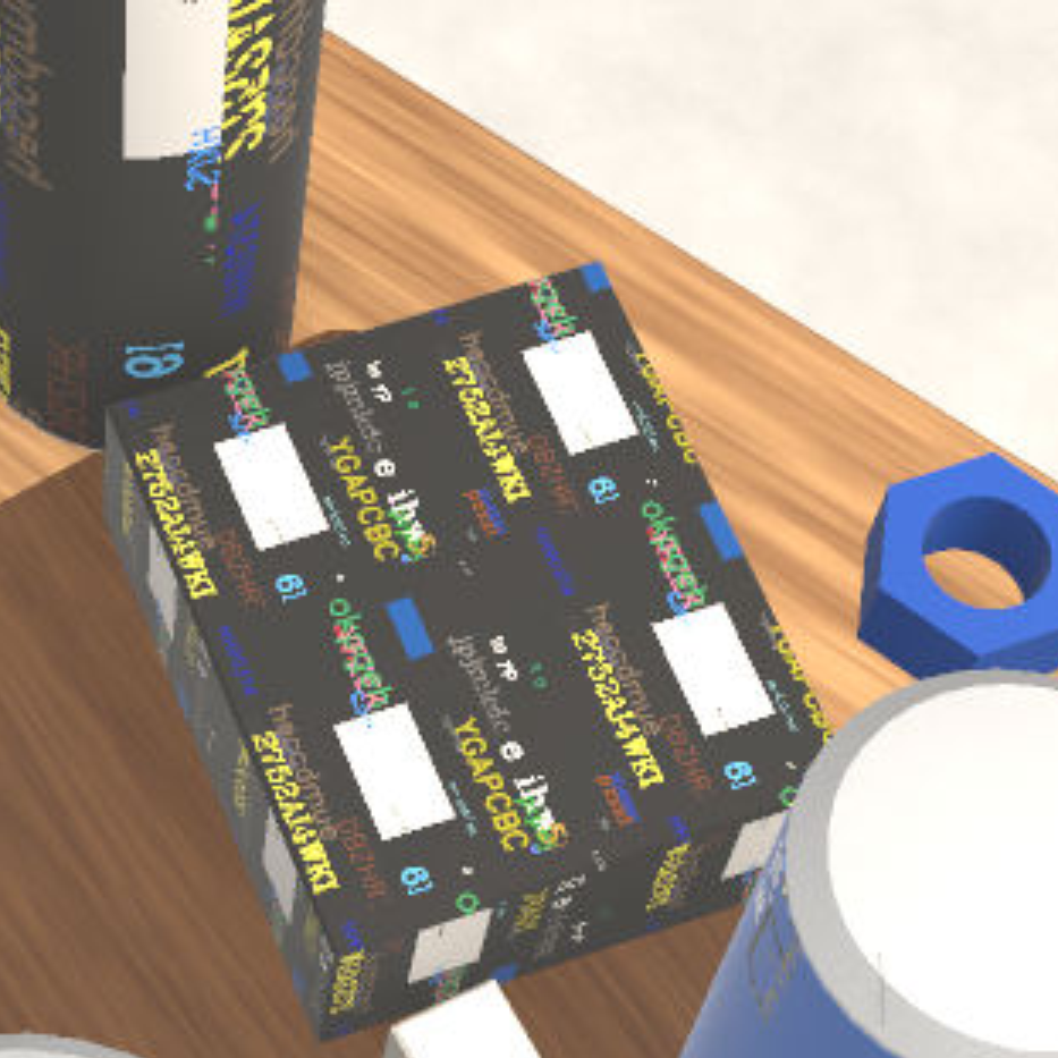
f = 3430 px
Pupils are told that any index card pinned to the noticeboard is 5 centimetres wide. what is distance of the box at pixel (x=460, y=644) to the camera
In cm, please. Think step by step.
Physical span ≈ 8.7 cm
Endpoints: (197, 748), (730, 531)
Span in pixels = √((730 − 197)² + (748 − 531)²) = 575 px
Depth = focal length × physical span ÷ span in pixels = 3430 × 8.7 ÷ 575 = 51.9 cm
